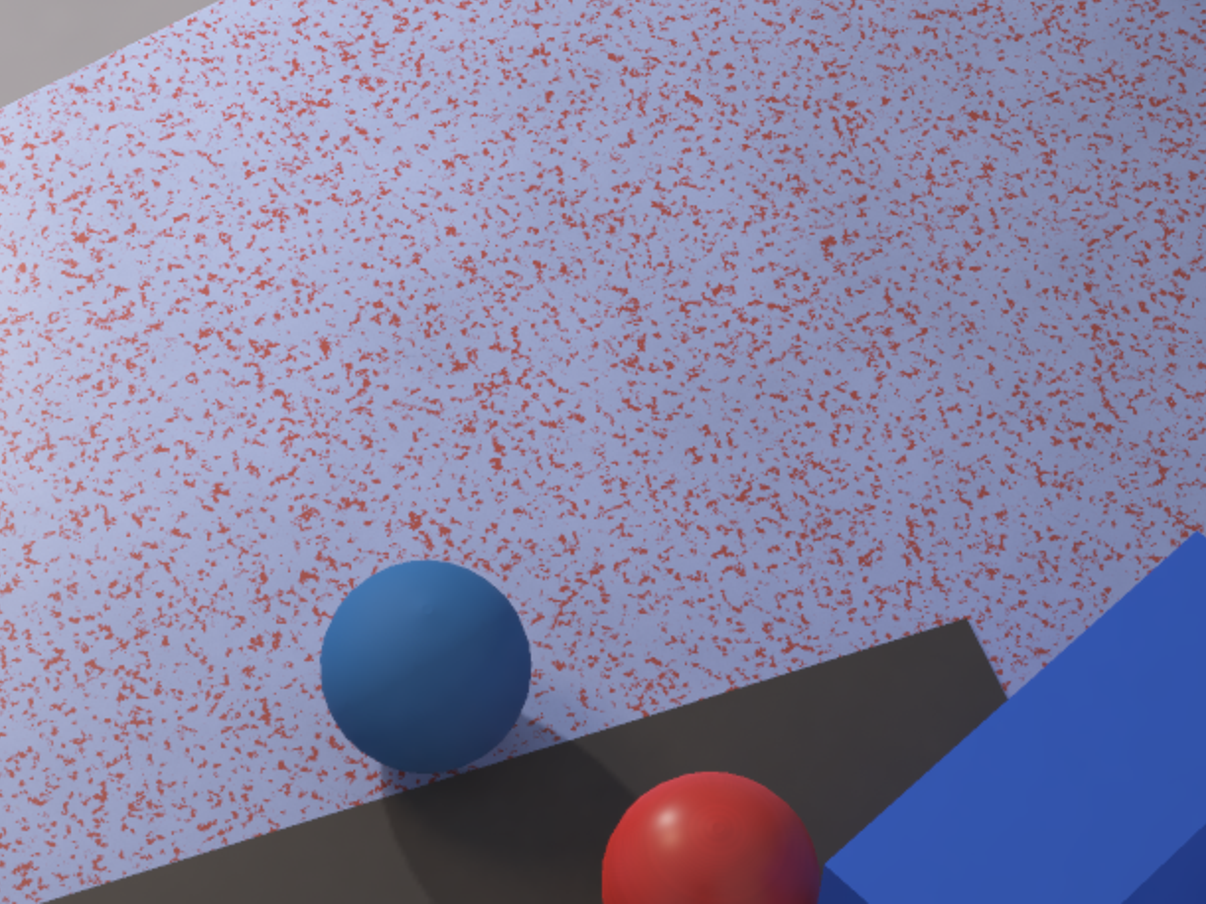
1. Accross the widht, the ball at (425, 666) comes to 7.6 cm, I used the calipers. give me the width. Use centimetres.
7.6 cm
